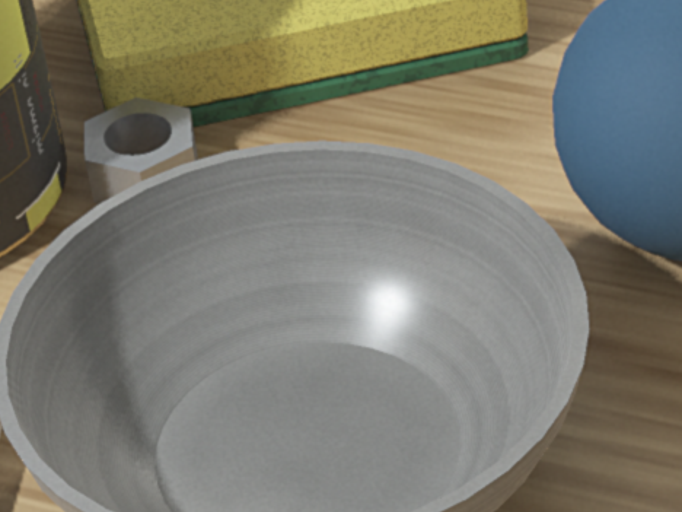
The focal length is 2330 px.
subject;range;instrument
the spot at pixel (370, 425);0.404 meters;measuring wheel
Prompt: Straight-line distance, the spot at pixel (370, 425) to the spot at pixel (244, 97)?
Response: Roughly 0.098 meters

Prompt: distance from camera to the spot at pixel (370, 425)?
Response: 0.404 meters

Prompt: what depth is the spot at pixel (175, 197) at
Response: Roughly 0.417 meters

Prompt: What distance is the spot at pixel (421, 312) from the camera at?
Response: Roughly 0.416 meters

